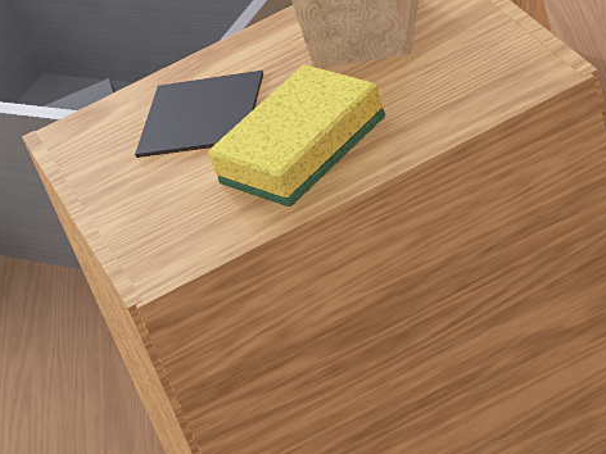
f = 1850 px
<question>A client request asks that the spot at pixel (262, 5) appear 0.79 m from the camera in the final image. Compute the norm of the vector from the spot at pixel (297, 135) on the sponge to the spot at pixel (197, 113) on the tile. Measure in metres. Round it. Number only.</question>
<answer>0.11</answer>
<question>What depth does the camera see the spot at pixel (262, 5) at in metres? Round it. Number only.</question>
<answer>1.49</answer>
